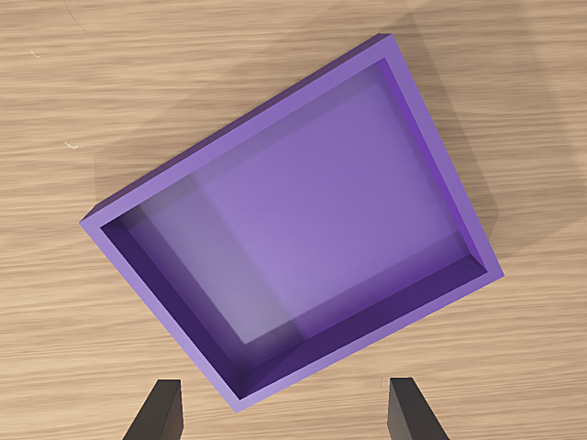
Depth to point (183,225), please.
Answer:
About 21.6 cm.
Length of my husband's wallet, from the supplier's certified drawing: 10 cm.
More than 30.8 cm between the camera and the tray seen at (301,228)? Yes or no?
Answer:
No.
